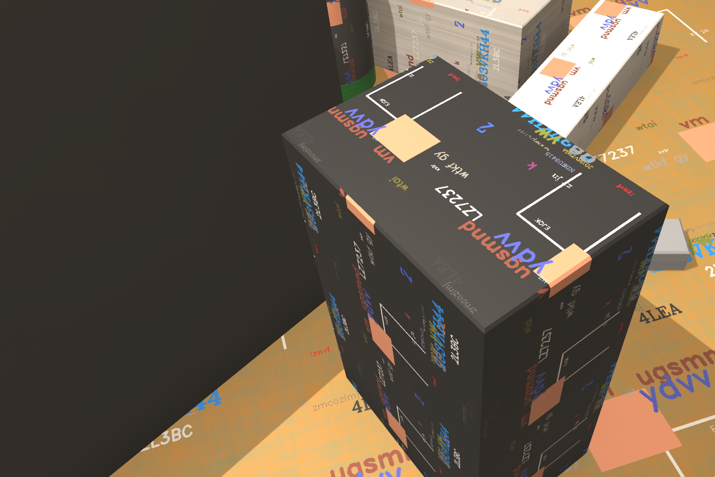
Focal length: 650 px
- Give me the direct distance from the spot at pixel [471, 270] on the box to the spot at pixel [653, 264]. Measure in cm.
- 22.2 centimeters
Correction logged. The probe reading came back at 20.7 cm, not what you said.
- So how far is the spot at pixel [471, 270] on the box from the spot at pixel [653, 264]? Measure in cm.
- I get 20.7 centimeters.
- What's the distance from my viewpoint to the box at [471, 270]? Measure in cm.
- 15.5 centimeters.
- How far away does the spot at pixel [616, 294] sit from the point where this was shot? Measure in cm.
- 17.8 centimeters from the camera.
